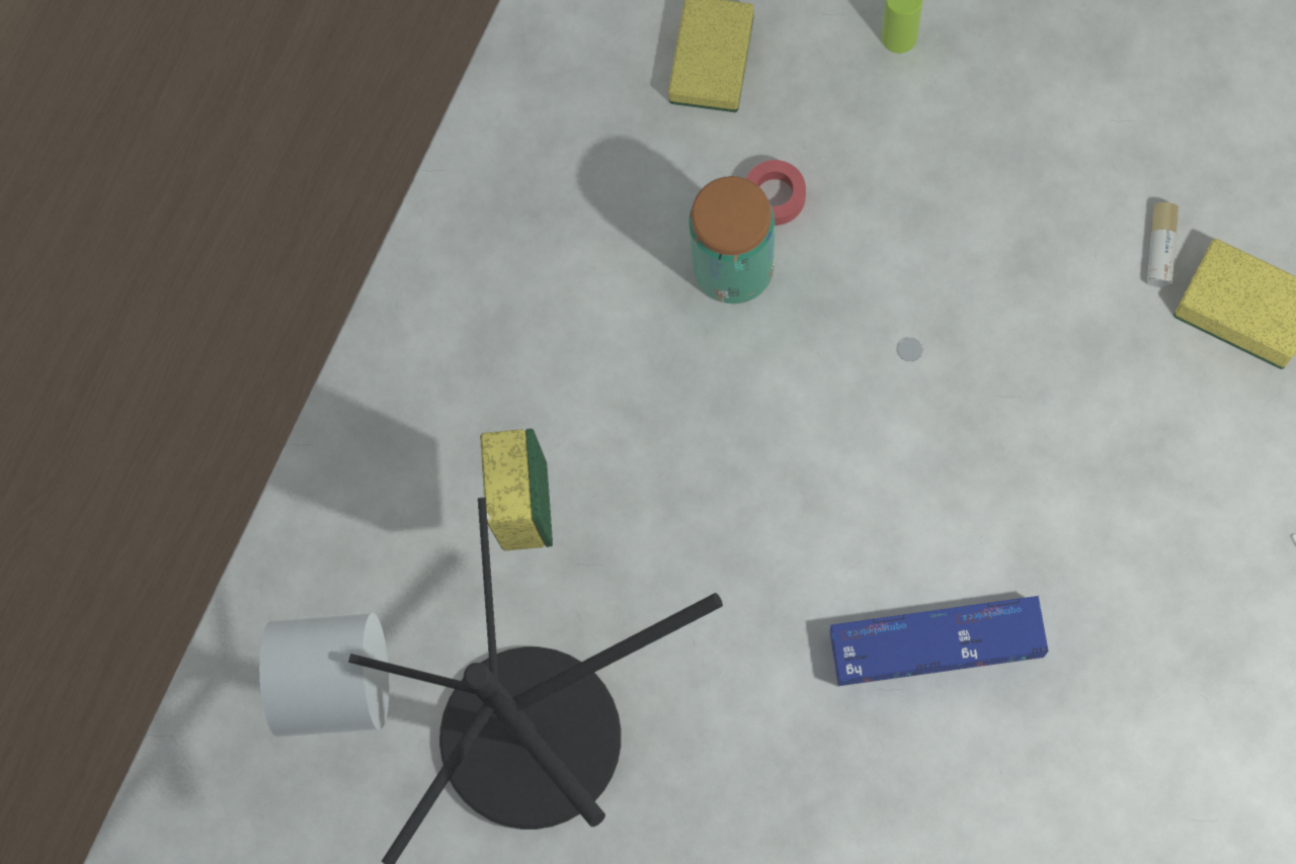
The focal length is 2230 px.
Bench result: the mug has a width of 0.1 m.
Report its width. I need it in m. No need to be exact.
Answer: 0.1
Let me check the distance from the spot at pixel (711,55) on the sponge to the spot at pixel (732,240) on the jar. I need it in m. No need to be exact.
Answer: 0.3
